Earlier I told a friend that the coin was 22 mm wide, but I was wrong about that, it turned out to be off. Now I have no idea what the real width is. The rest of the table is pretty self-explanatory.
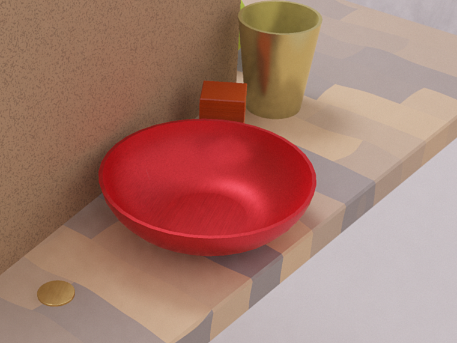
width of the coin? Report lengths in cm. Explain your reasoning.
Distance from the camera ~ 63.4 cm
Edge pixels: (37, 293), (74, 293)
Span in pixels = 74 - 37 = 37 px
Focal length ~ 930 px
Actual span = distance from the camera * span in pixels / focal length = 63.4 * 37 / 930 = 2.5 cm
